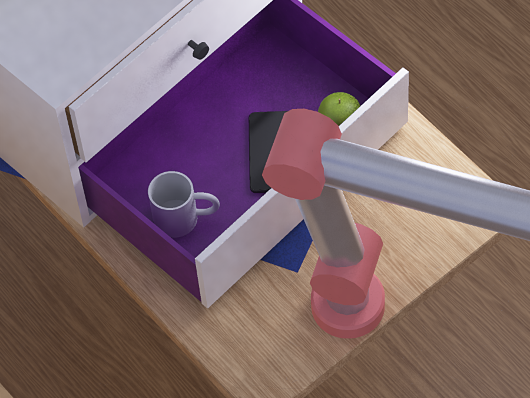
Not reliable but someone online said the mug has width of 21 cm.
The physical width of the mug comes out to 9 cm.
